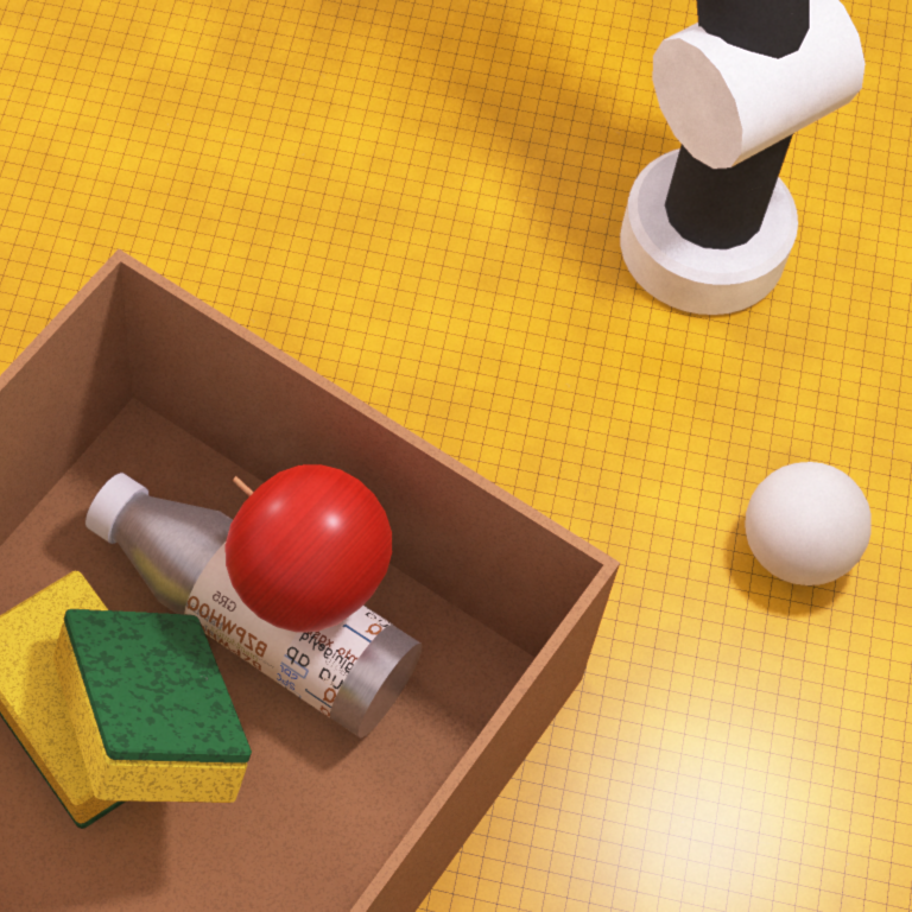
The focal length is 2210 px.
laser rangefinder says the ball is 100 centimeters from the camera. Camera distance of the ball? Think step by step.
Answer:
Distance ≈ 100.0 cm, as given
Answer: 100.0 cm
